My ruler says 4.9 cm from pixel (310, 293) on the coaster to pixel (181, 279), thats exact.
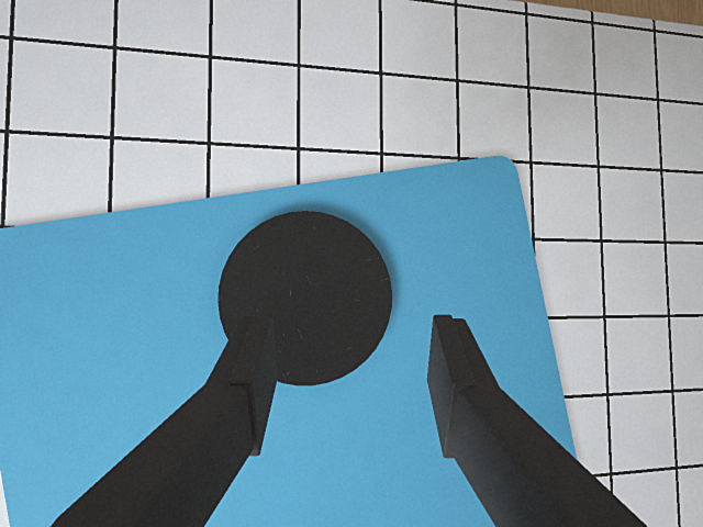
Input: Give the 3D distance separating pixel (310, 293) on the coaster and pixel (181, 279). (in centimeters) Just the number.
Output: 4.9
